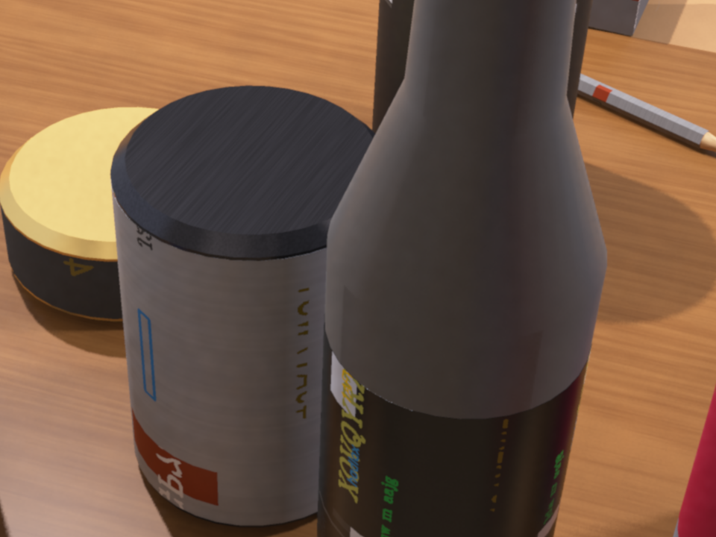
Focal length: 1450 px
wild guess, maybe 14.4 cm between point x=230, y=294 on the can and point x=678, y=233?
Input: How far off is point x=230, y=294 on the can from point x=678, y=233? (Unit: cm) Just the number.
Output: 23.4
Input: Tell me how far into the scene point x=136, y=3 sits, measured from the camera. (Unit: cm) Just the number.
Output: 64.9
